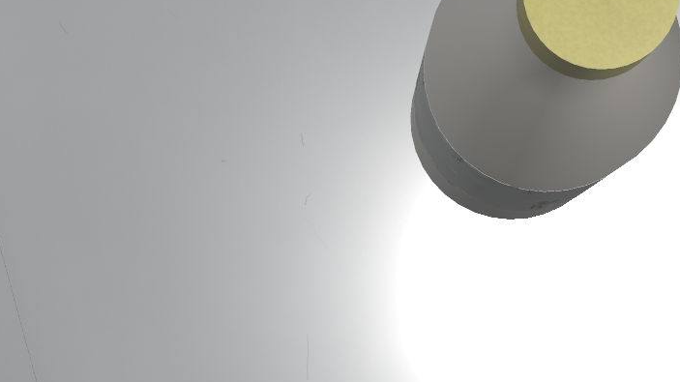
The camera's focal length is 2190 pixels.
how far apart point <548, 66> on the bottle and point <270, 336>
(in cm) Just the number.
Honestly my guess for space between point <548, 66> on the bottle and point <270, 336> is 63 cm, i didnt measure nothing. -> 23
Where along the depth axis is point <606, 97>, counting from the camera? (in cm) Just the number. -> 47.2
